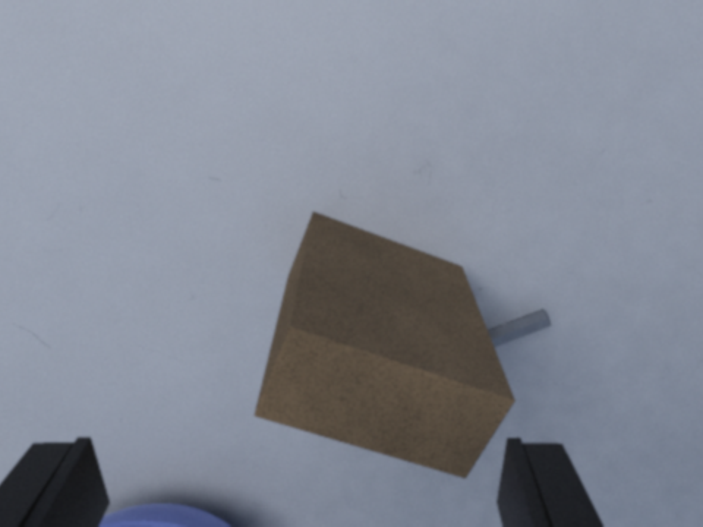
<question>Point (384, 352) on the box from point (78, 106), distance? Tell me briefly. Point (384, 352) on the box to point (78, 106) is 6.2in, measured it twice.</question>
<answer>The stated value is 6.2in.</answer>
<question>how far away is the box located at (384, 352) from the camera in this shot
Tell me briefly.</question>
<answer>Depth: 6.5in.</answer>
